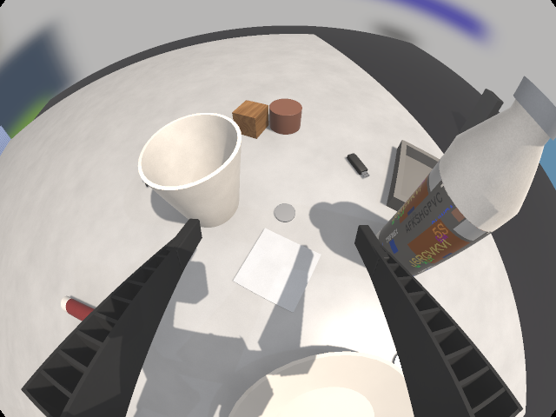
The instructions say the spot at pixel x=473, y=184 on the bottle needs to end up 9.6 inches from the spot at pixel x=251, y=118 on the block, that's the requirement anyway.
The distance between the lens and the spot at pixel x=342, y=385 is 4.8 inches.
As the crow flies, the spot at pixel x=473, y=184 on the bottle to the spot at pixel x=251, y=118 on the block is 9 inches.
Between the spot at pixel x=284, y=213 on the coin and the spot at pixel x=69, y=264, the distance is 10.8 inches.
